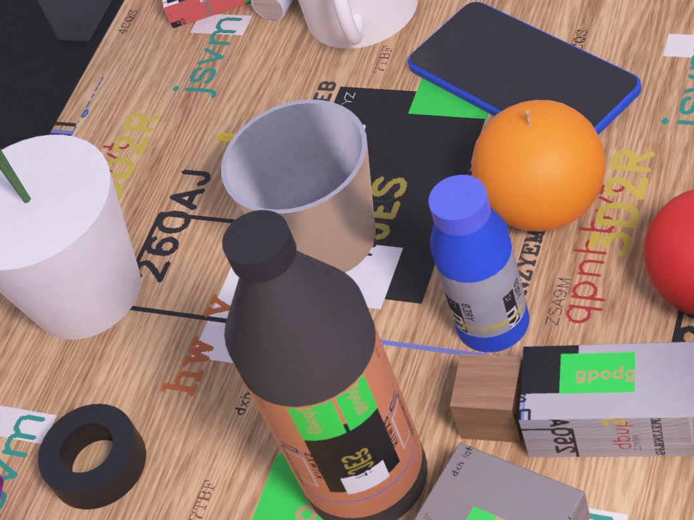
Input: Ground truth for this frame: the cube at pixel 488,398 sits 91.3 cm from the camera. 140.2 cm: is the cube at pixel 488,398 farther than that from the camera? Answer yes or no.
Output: No.
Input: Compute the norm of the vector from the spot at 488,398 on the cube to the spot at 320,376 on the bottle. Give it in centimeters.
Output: Approx. 16.6 cm.
